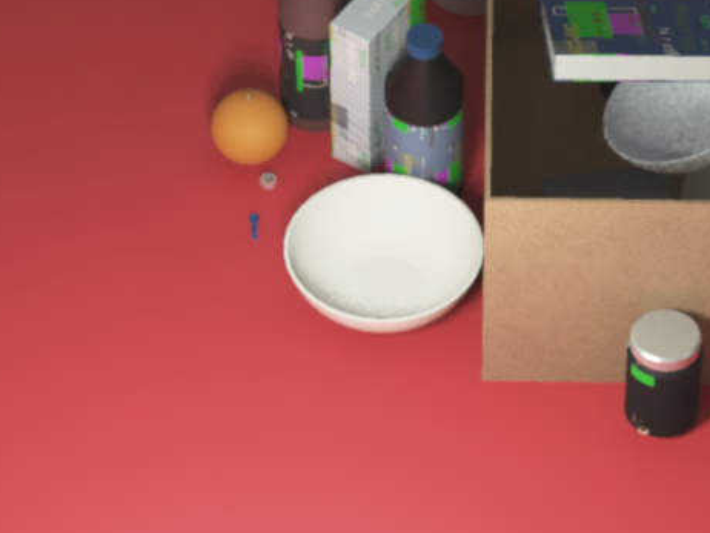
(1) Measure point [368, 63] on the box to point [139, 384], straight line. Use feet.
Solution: 1.1 ft.
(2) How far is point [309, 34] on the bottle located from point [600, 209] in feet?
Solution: 1.3 ft.
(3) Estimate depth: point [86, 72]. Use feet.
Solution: 13.3 ft.
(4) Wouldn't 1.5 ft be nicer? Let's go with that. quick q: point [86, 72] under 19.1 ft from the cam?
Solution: Yep.
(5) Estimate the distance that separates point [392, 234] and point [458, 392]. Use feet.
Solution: 0.6 ft.
